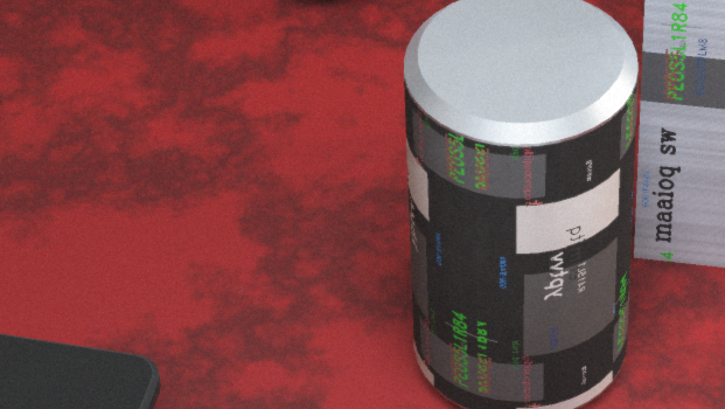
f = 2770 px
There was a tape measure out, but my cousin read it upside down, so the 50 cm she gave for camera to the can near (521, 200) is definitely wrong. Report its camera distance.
~77 cm
